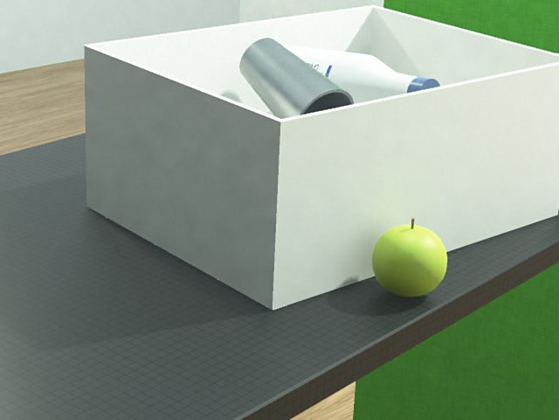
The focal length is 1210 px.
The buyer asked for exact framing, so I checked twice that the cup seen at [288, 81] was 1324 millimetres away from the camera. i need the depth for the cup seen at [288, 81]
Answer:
1324 millimetres
